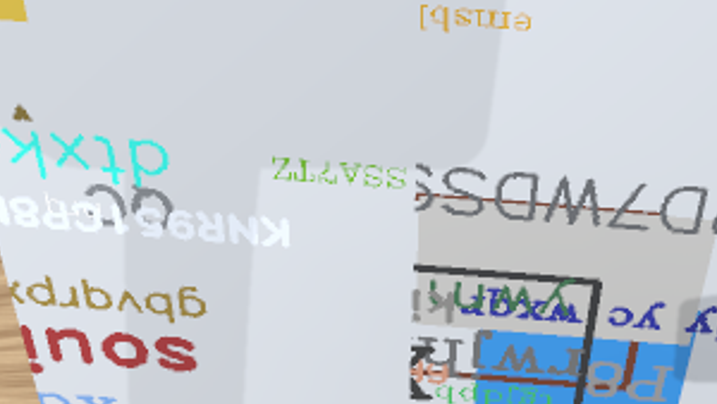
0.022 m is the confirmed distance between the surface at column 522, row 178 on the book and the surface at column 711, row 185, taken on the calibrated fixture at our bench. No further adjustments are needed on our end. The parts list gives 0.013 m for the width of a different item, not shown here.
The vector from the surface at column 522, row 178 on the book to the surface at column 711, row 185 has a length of 0.022 m.
